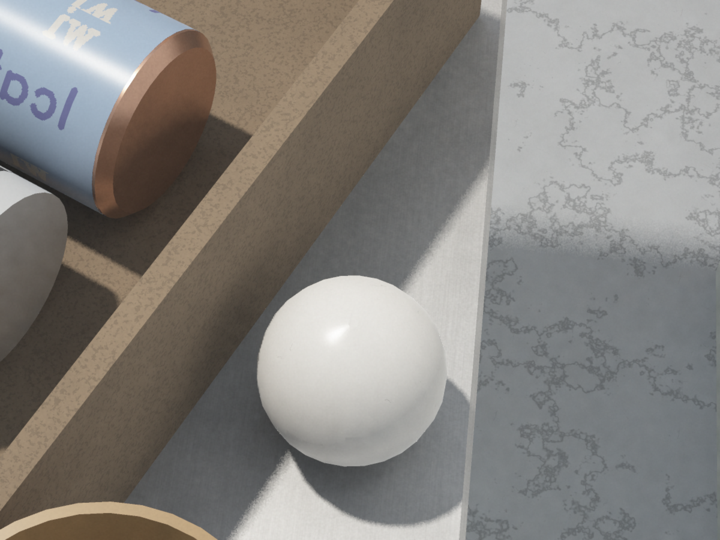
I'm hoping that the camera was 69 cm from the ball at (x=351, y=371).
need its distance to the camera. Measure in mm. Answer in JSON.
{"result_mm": 483}

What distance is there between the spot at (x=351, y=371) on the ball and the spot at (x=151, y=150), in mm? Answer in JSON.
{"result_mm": 110}

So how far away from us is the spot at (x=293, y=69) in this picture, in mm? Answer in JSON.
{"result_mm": 604}

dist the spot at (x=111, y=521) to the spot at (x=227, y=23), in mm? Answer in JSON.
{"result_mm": 242}

